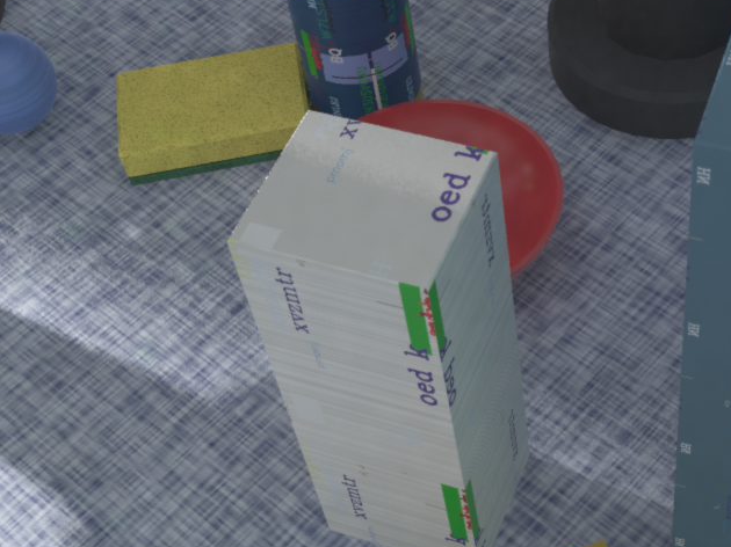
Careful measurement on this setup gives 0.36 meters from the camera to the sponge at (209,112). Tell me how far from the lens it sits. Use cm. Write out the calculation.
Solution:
Depth = 36.0 cm, as given
There's nothing to calculate: the depth is 36.0 cm.
